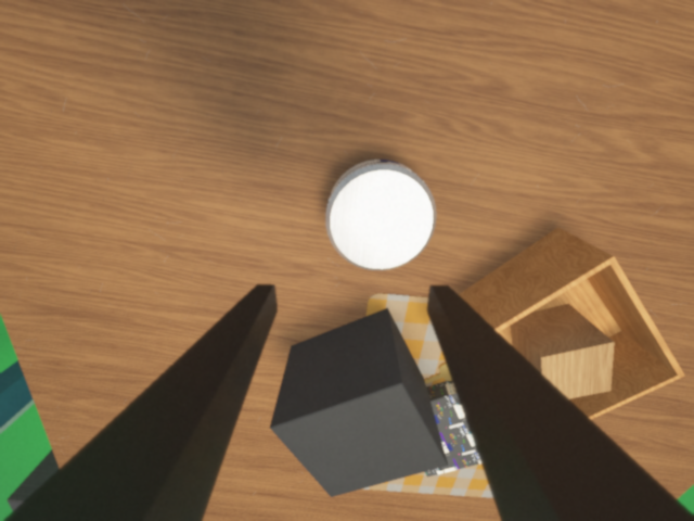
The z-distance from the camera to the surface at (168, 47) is 0.21 m.
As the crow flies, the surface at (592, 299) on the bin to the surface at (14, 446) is 2.91 m.
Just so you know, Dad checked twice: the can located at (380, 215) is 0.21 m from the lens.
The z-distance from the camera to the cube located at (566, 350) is 0.23 m.
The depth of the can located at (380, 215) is 0.21 m.
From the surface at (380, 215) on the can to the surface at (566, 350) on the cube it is 0.18 m.
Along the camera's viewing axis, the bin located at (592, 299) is 0.27 m out.
